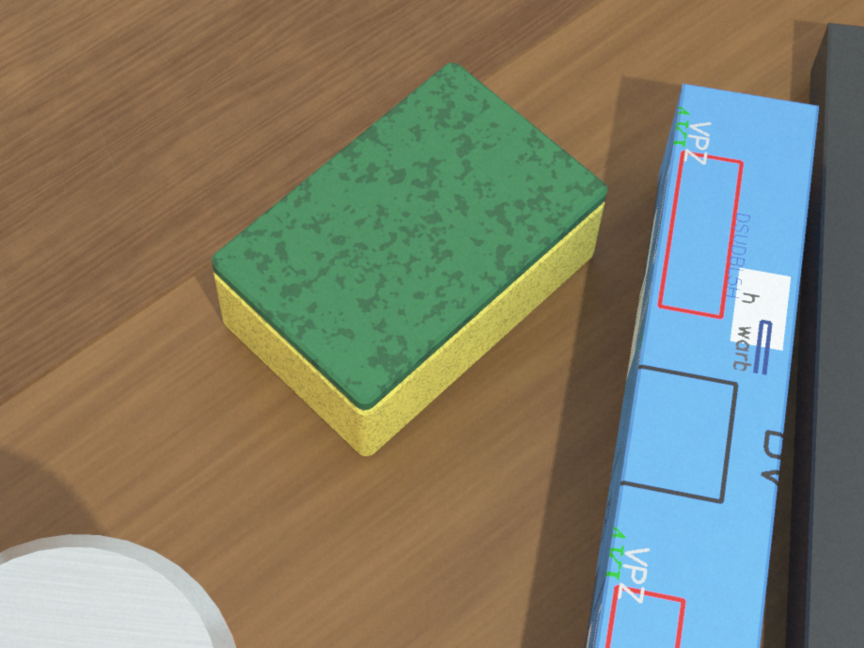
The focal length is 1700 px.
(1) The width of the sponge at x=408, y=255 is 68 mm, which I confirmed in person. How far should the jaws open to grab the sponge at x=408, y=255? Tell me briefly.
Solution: 68 mm, as you mentioned.
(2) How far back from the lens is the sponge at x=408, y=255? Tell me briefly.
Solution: Depth: 450 mm.
